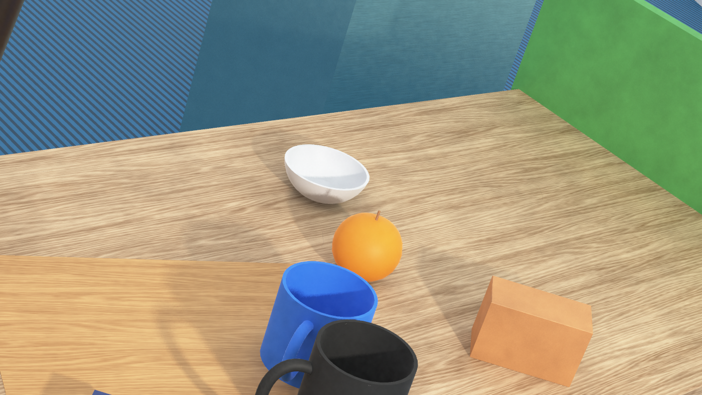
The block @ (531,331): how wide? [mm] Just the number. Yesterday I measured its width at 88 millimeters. 88
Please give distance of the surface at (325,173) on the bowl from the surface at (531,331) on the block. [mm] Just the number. 284
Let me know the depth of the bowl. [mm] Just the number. 1292
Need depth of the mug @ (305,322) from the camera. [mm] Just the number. 984
